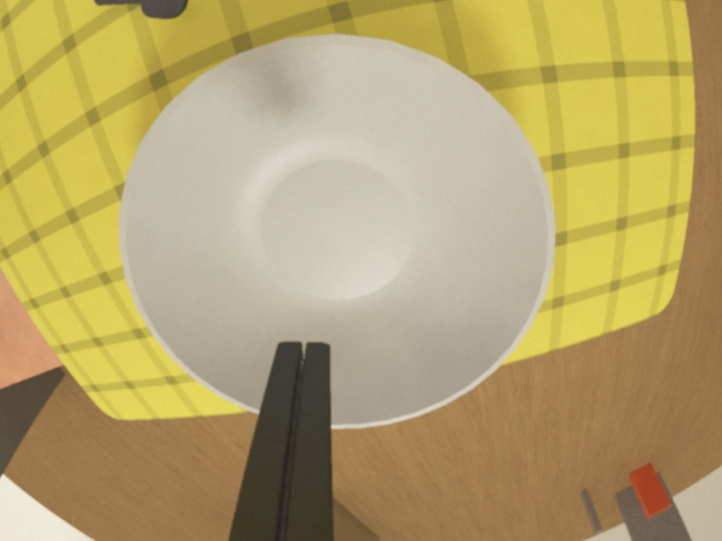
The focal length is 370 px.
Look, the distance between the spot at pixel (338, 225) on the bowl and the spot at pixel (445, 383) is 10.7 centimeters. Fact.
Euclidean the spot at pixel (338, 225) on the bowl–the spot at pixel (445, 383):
10.7 centimeters
